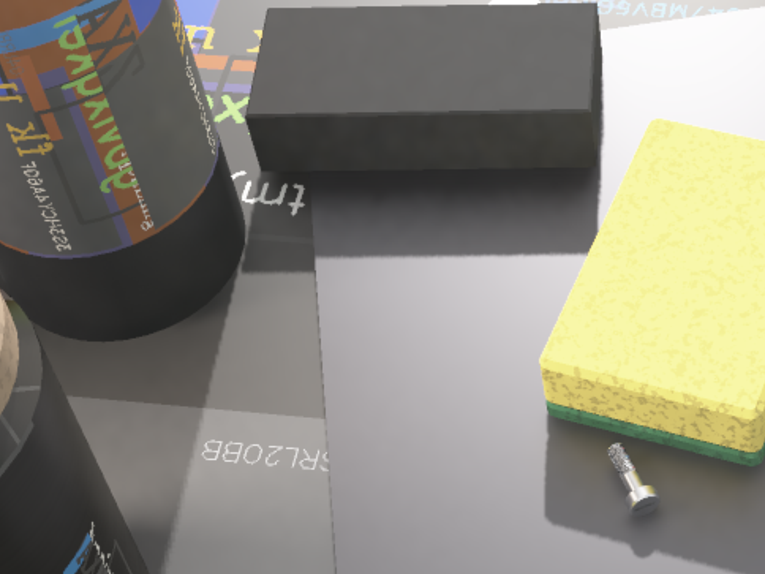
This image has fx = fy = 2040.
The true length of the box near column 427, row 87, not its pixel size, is 0.11 m.
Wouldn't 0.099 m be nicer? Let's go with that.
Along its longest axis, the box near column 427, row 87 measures 0.11 m.
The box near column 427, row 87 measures 0.054 m across.
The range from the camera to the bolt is 0.568 m.
